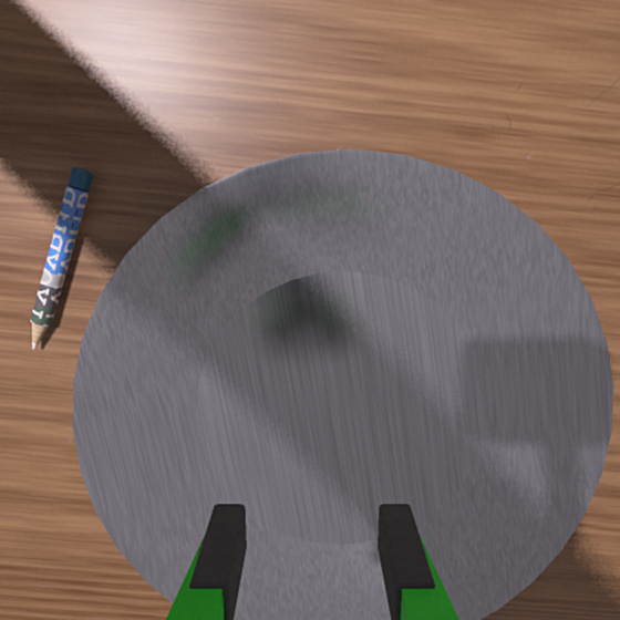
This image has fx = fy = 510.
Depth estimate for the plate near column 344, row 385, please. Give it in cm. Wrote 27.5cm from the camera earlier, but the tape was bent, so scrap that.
Depth: 25 centimeters.
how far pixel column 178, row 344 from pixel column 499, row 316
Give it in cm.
About 15.1 centimeters apart.
